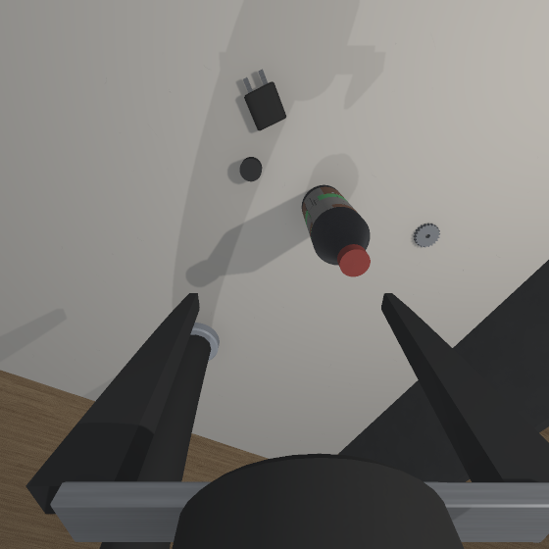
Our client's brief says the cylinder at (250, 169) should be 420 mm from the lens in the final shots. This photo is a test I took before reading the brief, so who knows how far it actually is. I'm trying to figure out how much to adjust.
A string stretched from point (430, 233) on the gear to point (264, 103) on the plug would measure 331 mm.
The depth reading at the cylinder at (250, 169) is 434 mm.
